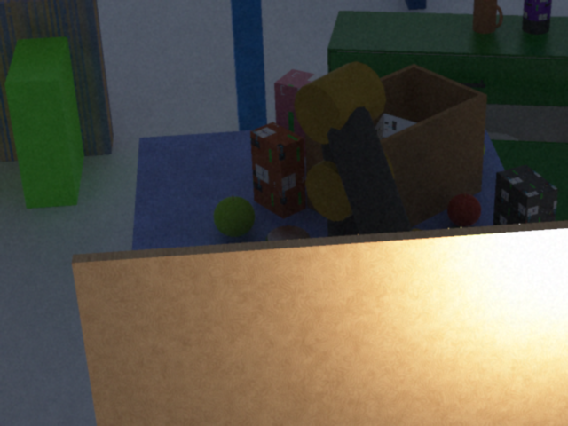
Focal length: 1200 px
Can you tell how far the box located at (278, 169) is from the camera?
Roughly 2.36 metres from the viewpoint.

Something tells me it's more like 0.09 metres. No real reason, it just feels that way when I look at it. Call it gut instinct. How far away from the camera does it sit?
Its depth is about 2.36 metres.

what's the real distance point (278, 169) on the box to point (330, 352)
Around 0.76 metres, point to point.

